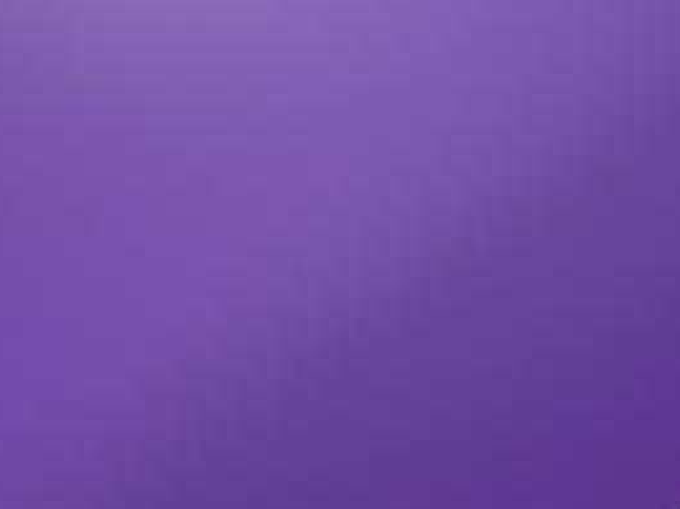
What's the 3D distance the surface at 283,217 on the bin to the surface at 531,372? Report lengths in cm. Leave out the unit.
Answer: 4.9
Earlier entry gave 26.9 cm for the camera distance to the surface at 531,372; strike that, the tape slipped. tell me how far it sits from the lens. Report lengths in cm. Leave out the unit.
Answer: 26
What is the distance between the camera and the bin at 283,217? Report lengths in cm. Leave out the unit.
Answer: 24.4
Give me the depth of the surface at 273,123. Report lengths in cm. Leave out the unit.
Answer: 23.8
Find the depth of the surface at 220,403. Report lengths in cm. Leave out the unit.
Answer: 25.5
